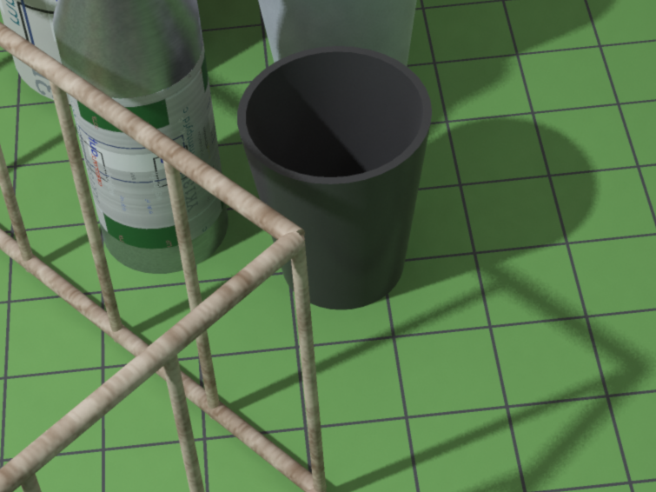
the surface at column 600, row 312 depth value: 57.2 cm
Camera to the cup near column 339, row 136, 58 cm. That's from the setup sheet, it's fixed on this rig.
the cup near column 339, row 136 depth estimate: 58 cm
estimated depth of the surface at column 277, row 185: 52.4 cm
